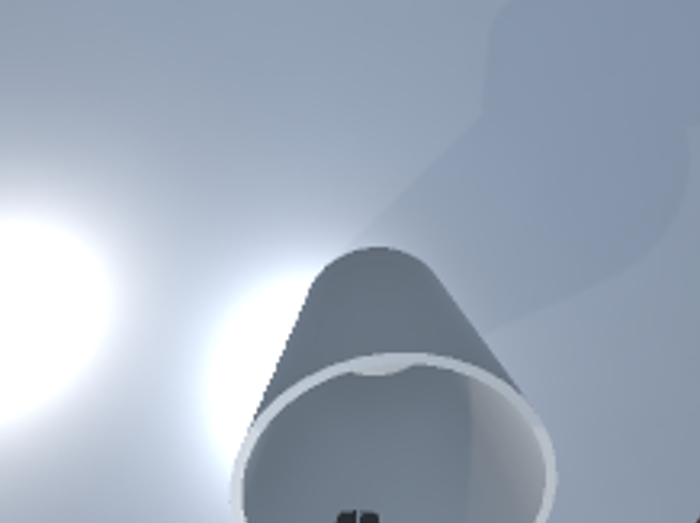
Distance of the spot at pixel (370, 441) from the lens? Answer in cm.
Around 24.5 cm.
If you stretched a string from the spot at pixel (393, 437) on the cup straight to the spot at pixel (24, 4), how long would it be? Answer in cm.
Around 19.9 cm.
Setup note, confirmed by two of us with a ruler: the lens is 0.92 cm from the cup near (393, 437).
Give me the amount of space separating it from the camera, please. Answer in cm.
It looks closer to 24.6 cm, so I'd double-check that 0.92 cm.
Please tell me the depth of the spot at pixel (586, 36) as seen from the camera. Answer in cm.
Around 23.5 cm.
